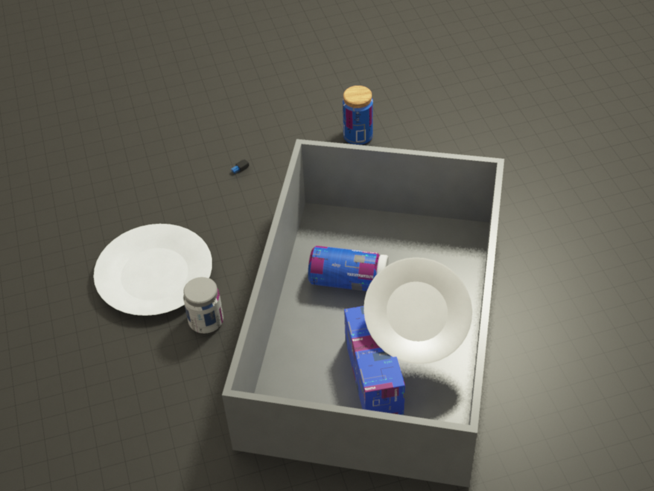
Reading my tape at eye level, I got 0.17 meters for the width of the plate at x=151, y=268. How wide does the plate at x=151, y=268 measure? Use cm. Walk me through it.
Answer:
Actual size = 17.0 cm (from the question)
Answer: 17.0 cm
